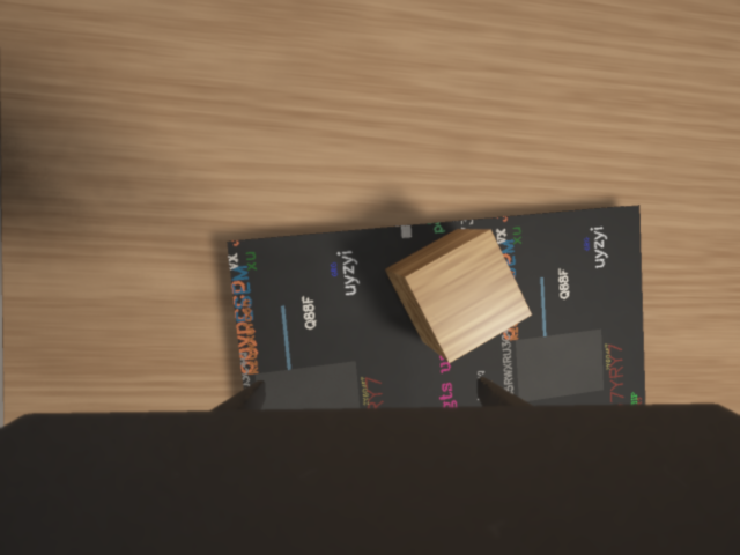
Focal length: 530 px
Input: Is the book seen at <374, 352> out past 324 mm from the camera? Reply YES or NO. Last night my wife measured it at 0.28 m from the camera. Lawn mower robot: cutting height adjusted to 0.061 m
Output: NO
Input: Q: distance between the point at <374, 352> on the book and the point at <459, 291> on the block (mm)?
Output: Straight line: 65 mm.
